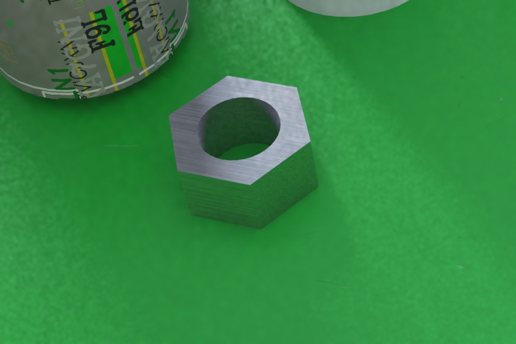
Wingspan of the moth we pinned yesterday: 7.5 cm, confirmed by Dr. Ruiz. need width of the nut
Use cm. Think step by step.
Distance from the camera: about 36.1 cm
Opposite edges: (176, 164), (310, 140)
Apparent span = sqrt((310 - 176)^2 + (164 - 140)^2) = 136 px
Focal length: about 1280 px
Actual span = distance from the camera * apparent span / focal length = 36.1 * 136 / 1280 = 3.8 cm
